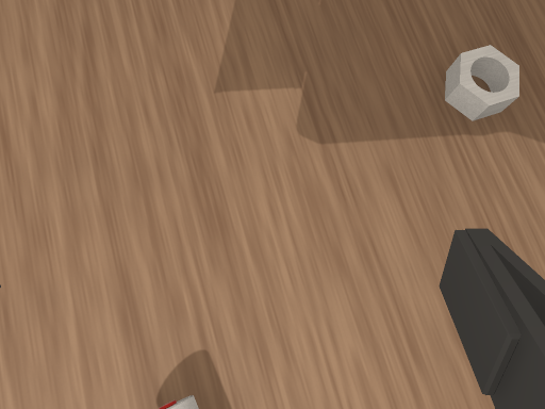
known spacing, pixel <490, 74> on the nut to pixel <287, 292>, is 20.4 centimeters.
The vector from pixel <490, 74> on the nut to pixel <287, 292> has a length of 20.4 centimeters.
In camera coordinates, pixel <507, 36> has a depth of 34.4 centimeters.
